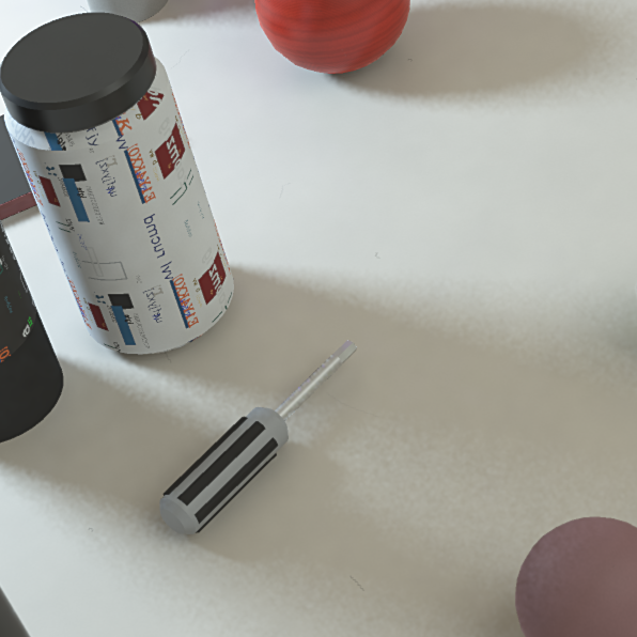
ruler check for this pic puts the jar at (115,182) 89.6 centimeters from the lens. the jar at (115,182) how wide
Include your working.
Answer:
Distance from the camera = 89.6 cm, as given
Edges: (39, 209), (193, 158)
Size in the image = sqrt((193 - 39)^2 + (209 - 158)^2) = 162 px
Focal length ≈ 2210 px
Actual size = distance from the camera * size in the image / focal length = 89.6 * 162 / 2210 = 6.6 cm
